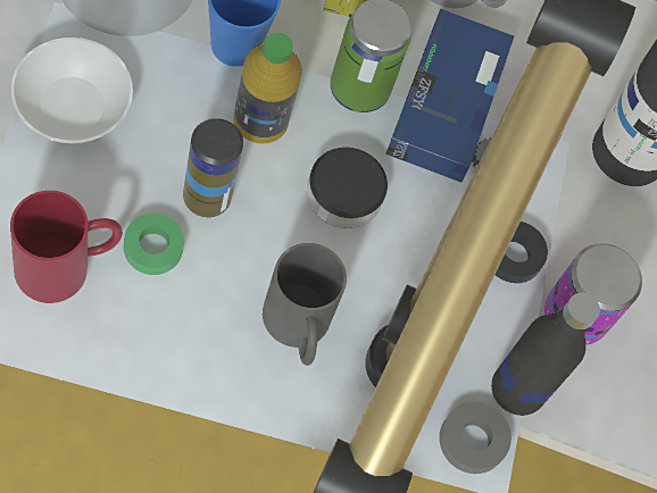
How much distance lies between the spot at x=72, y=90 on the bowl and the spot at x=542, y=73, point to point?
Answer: 691 millimeters
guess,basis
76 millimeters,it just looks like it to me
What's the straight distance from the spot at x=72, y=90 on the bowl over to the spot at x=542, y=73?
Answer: 691 millimeters
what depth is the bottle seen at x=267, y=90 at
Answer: 1620 millimeters
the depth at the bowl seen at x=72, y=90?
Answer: 1711 millimeters
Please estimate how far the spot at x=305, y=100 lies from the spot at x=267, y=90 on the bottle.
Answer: 139 millimeters
